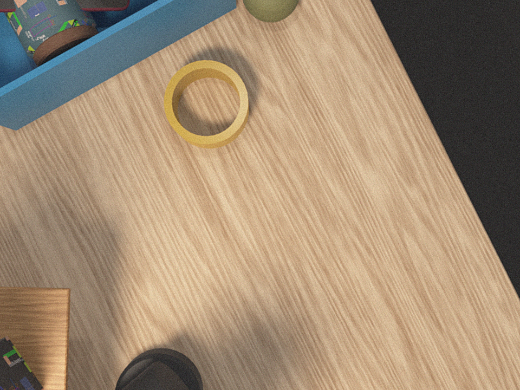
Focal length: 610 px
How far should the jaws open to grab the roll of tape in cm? 9.8
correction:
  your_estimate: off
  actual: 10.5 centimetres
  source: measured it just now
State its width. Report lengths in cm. 10.5
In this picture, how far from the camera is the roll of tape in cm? 75.3
